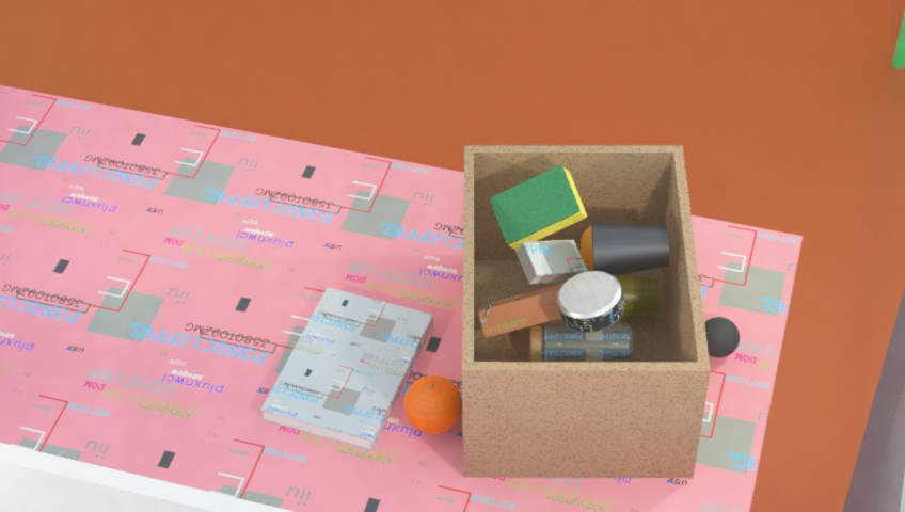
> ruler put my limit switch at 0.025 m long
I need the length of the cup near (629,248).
0.1 m
